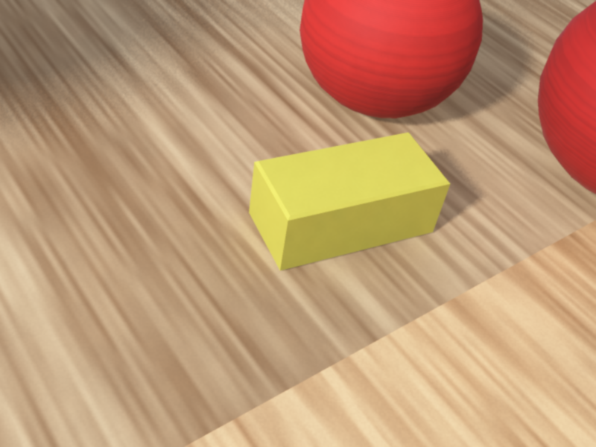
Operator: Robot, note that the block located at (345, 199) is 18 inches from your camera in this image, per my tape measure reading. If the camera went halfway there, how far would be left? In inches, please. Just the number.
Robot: 9
